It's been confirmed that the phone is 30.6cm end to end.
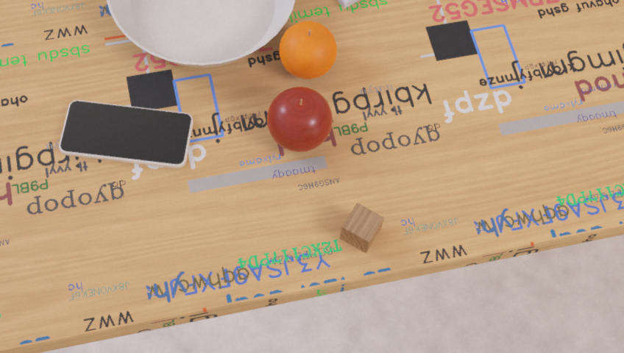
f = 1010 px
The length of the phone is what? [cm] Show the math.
Real size = 30.6 cm (given)
Answer: 30.6 cm
